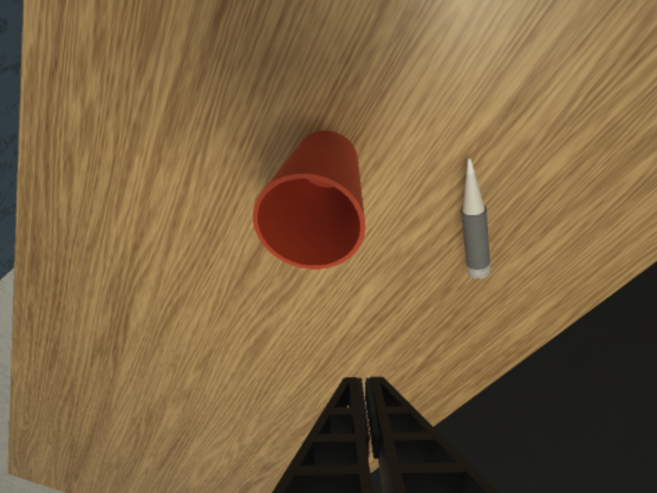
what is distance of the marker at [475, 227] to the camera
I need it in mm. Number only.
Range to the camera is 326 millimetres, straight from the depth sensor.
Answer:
326
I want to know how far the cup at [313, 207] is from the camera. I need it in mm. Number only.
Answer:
318
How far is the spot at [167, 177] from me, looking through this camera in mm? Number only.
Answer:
355
